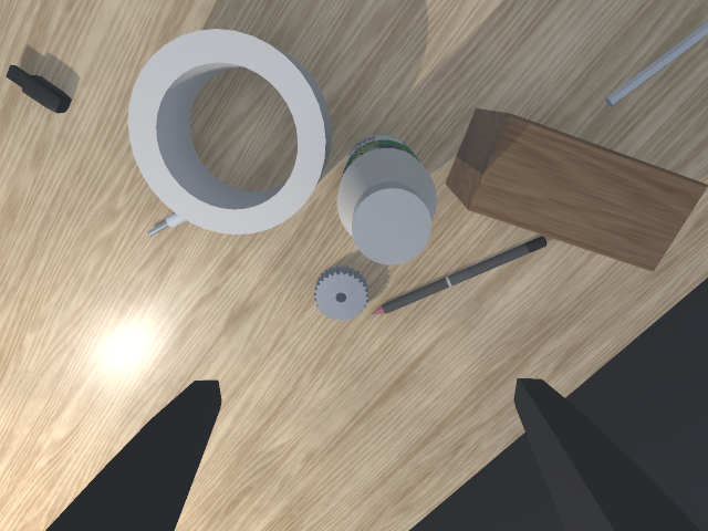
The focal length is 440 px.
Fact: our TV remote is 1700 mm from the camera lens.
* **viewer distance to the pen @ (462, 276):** 303 mm
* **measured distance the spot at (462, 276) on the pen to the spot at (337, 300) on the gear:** 89 mm
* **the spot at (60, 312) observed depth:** 331 mm
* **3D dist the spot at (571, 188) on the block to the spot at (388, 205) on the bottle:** 110 mm
